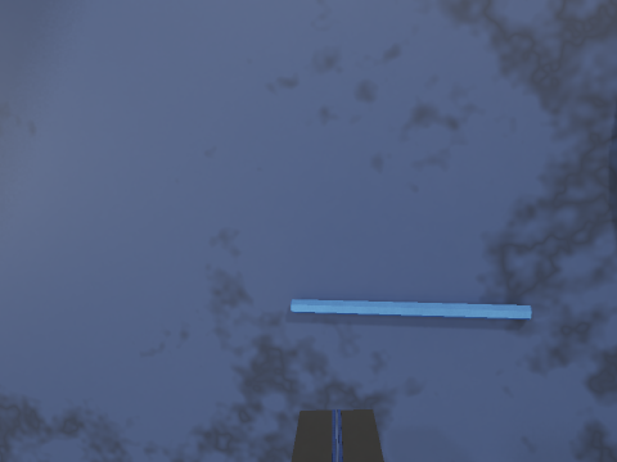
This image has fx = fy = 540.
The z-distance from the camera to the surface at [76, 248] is 20.9 cm.
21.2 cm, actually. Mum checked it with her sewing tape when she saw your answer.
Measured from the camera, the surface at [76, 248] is 21.2 cm away.
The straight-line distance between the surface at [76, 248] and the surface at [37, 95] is 5.8 cm.
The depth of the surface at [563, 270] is 17.7 cm.
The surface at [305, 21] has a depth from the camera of 17.8 cm.
